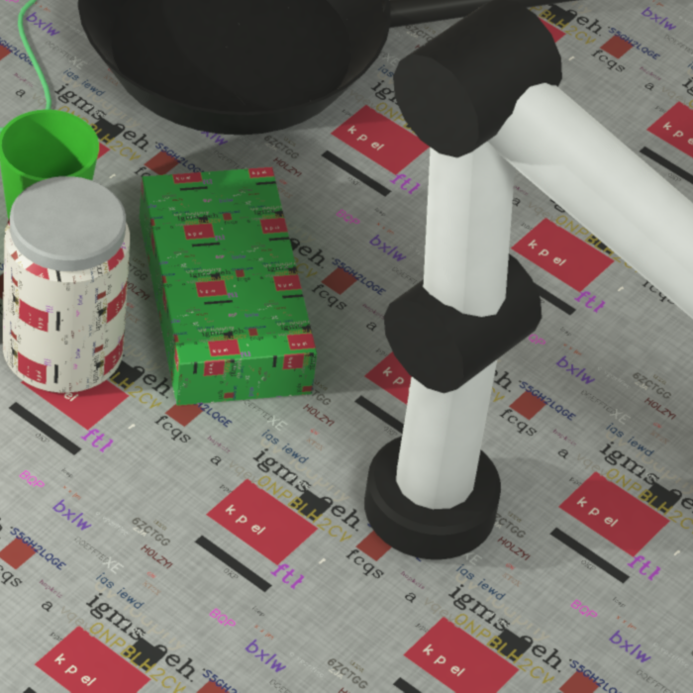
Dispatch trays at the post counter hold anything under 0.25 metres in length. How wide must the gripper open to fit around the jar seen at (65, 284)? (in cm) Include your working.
Depth ~ 225.5 cm
Opposite edges: (4, 283), (127, 285)
Span in the image = sqrt((127 - 4)**2 + (285 - 283)**2) = 123 px
Focal length ~ 3310 px
Real span = depth * span in the image / focal length = 225.5 * 123 / 3310 = 8.4 cm
